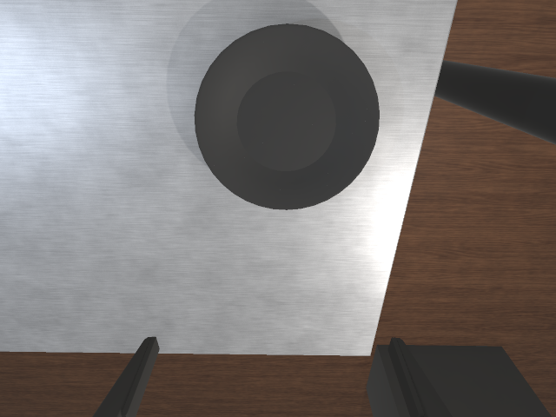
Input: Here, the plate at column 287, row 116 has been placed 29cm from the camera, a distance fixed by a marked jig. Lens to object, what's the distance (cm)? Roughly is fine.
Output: 29cm
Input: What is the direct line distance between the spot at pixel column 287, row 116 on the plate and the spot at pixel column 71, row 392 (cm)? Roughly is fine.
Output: 216cm
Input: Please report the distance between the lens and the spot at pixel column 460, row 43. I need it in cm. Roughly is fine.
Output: 90cm
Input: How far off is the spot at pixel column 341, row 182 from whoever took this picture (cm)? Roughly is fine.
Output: 31cm
